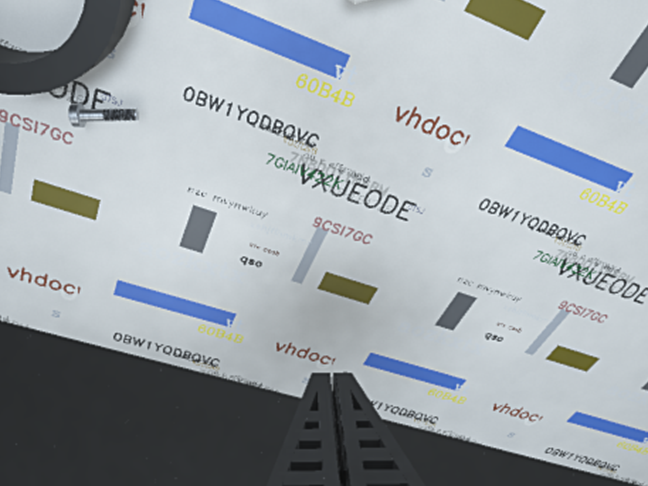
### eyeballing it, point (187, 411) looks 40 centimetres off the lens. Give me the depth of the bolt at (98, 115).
22.2 centimetres

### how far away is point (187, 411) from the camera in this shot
51.8 centimetres

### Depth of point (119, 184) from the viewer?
25.1 centimetres

